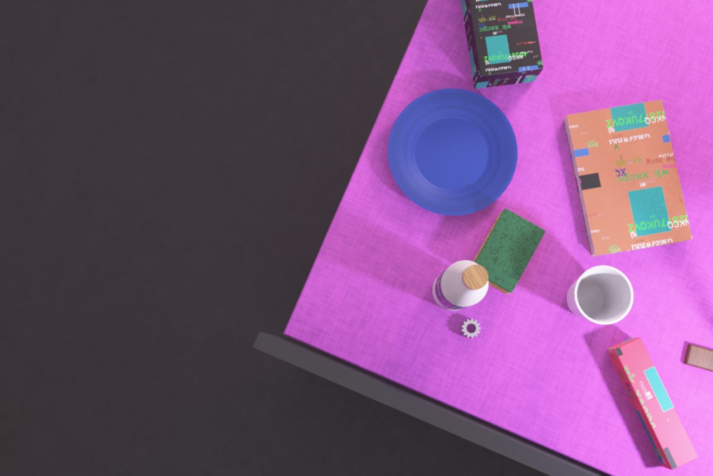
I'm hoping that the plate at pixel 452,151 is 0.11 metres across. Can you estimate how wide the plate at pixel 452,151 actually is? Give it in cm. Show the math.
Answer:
Depth ≈ 128.4 cm
Edges: (387, 151), (517, 151)
Apparent size = 517 - 387 = 130 px
Focal length ≈ 870 px
True size = depth × apparent size / focal length = 128.4 × 130 / 870 = 19.2 cm
